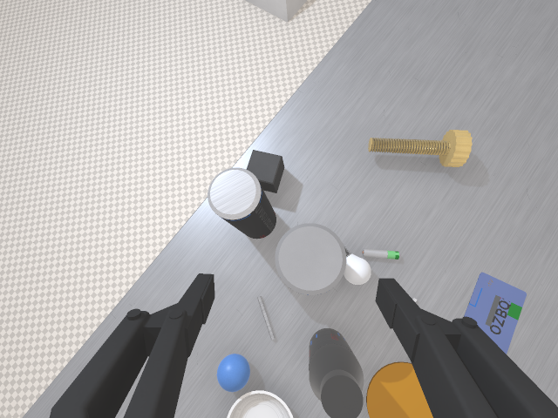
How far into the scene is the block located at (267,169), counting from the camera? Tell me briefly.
That's 361 millimeters.
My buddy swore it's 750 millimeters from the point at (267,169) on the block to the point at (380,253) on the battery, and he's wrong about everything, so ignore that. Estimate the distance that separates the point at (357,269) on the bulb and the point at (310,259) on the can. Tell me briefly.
approx 104 millimeters
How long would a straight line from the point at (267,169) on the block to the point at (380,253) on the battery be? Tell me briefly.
My estimate is 184 millimeters.
